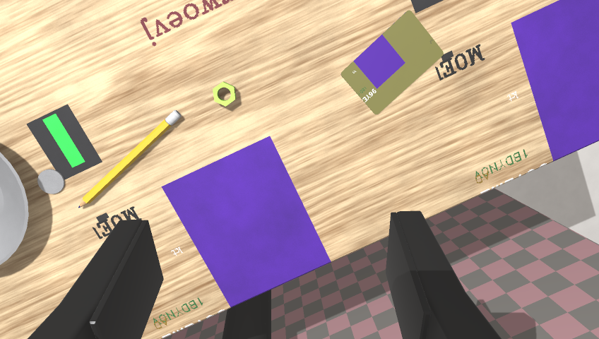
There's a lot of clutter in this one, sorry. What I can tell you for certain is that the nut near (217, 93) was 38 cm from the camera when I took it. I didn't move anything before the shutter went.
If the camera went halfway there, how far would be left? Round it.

That would be 19 cm.

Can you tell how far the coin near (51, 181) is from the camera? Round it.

40 cm.

